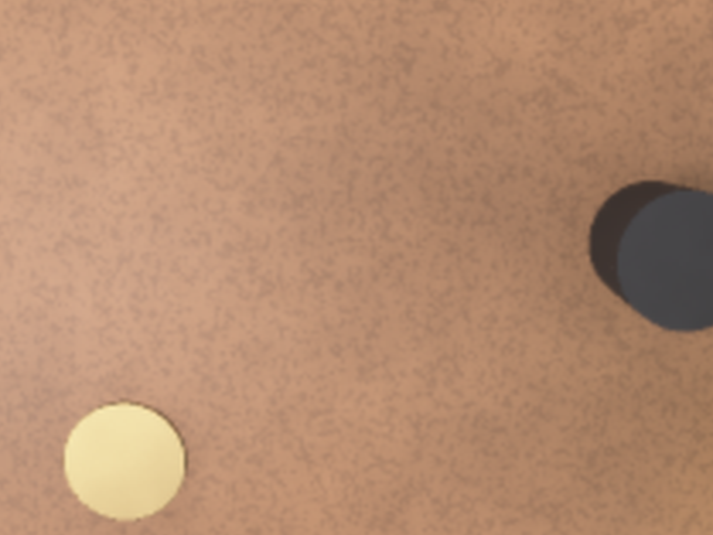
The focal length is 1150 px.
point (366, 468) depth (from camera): 223 mm
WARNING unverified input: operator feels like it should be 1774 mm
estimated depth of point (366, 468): 223 mm
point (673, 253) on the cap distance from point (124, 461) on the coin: 111 mm
